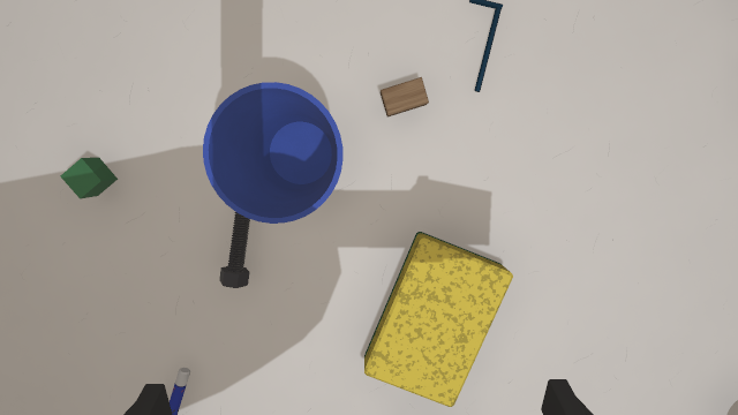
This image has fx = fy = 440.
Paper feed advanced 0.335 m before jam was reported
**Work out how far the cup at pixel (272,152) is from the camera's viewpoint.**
approximately 0.321 m

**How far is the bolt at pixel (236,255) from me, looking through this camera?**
approximately 0.321 m

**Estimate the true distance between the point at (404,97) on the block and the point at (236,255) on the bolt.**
approximately 0.165 m

